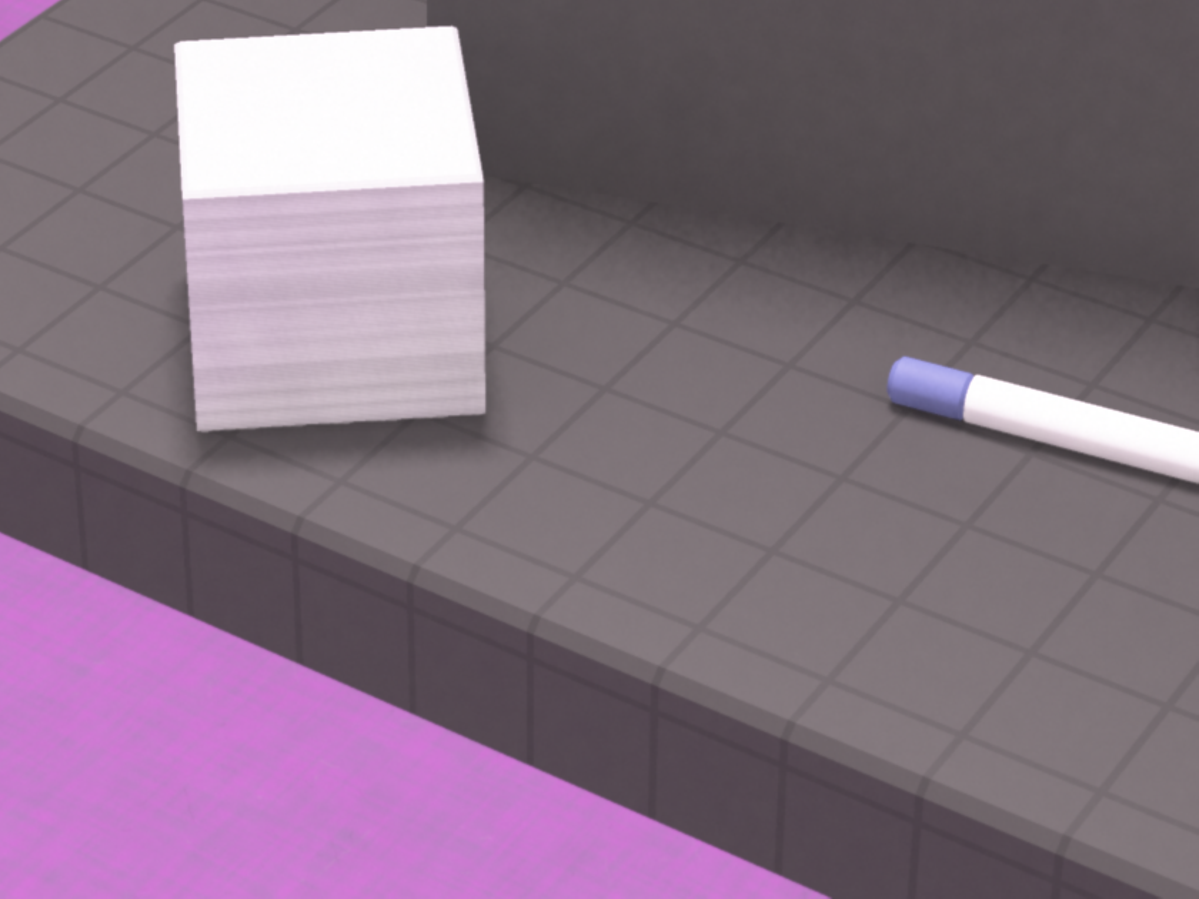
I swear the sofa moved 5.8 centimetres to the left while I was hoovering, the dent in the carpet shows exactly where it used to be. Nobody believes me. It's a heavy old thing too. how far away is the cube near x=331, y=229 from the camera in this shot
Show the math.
True size ≈ 4.5 cm
Endpoints: (186, 237), (482, 220)
Size in pixels = √((482 - 186)² + (237 - 220)²) = 296 px
Focal length ≈ 3790 px
Distance = focal length × true size / size in pixels = 3790 × 4.5 / 296 = 57.6 cm
